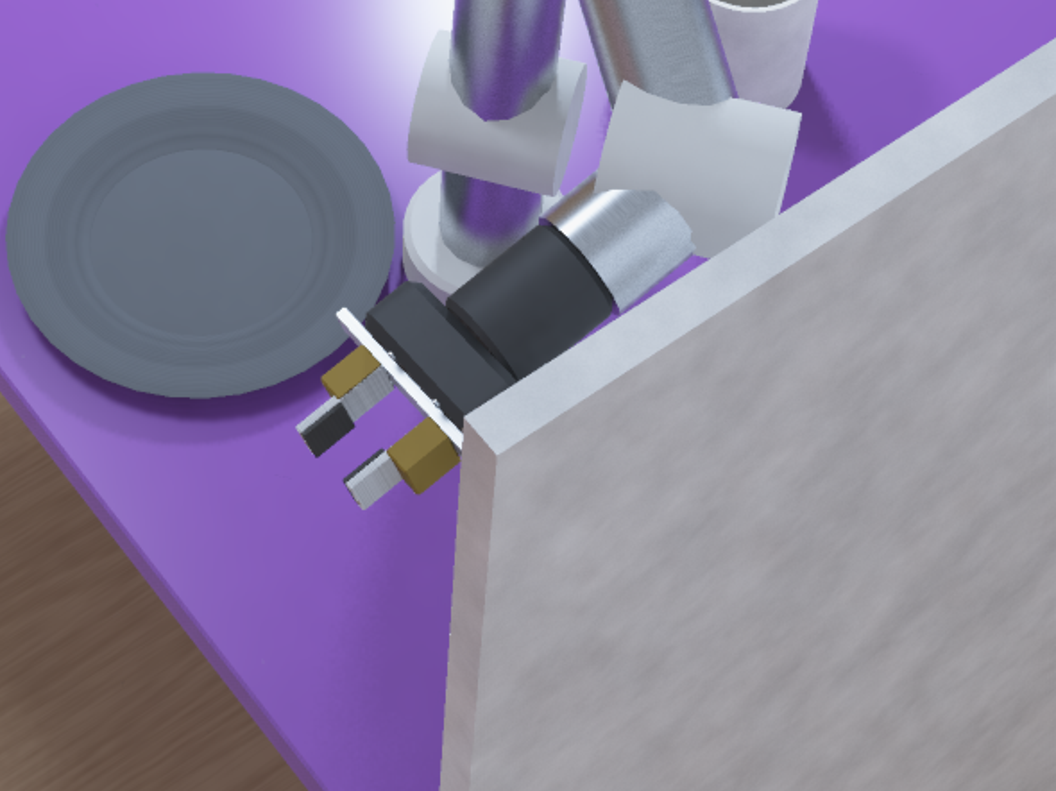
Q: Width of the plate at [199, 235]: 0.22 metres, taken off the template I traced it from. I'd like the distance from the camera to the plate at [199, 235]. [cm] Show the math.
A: Real size ≈ 22.0 cm (as stated)
Endpoints: (8, 226), (392, 244)
Apparent size = √((392 - 8)² + (244 - 226)²) = 384 px
Focal length ≈ 3230 px
Distance from the camera = focal length · real size / apparent size = 3230 · 22.0 / 384 = 185.1 cm
